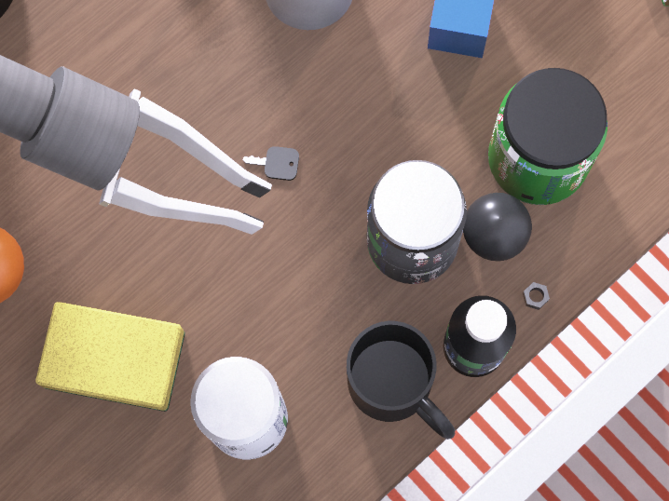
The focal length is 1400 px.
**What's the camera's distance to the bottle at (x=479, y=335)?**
103.9 centimetres

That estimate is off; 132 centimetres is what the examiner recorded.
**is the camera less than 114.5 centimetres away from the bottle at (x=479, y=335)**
No

